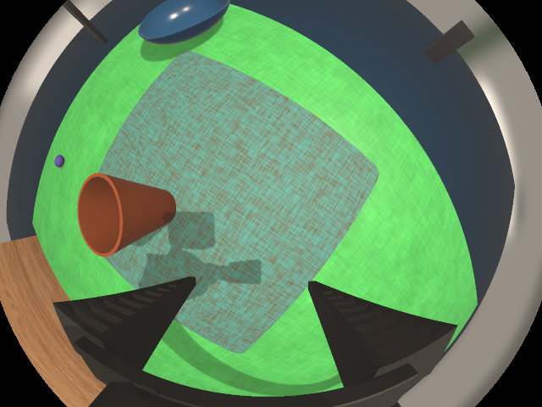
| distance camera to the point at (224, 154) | 21 centimeters |
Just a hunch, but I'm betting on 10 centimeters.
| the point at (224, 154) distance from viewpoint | 21 centimeters |
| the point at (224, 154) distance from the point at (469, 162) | 245 centimeters |
